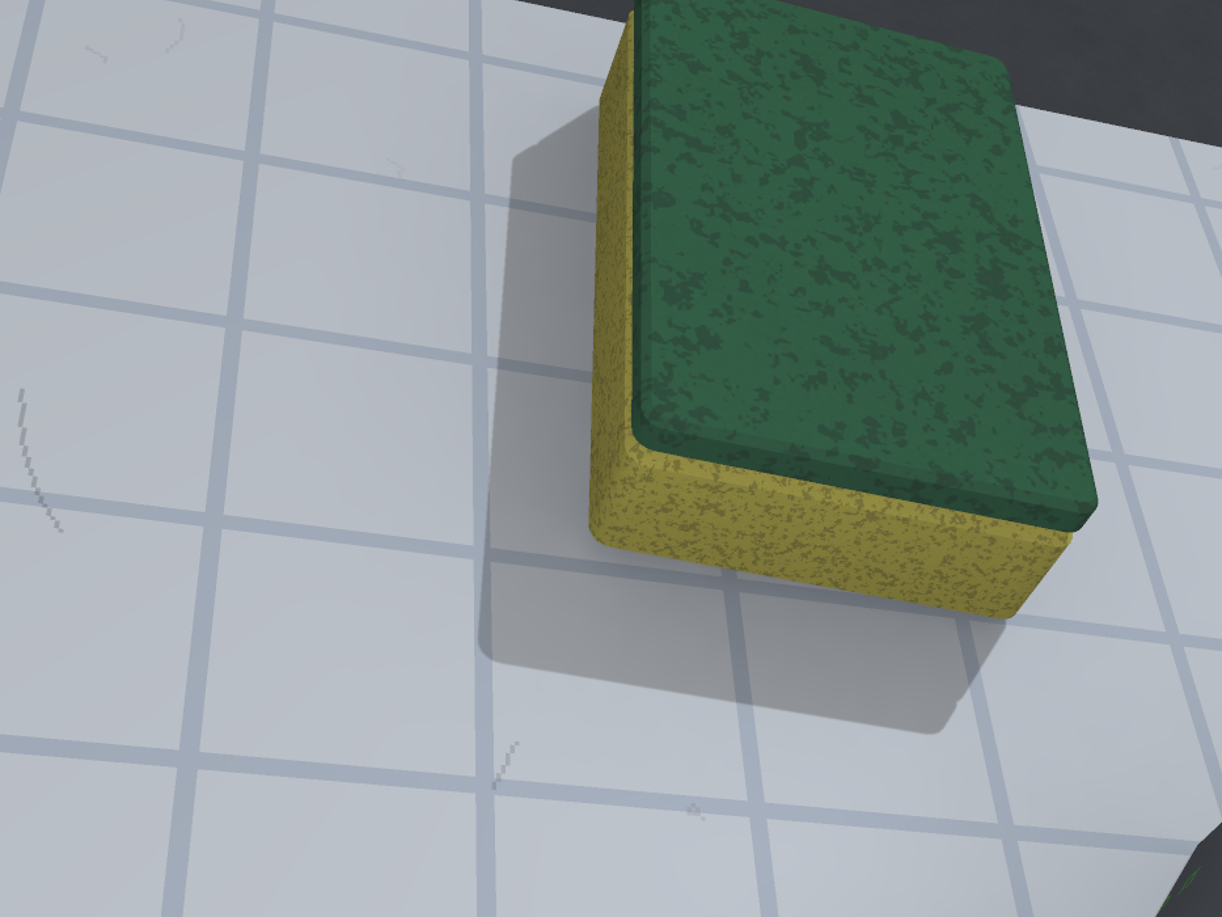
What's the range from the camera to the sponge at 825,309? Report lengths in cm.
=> 23.5cm.
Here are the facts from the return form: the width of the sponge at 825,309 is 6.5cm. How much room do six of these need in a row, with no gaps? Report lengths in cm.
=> 39cm.
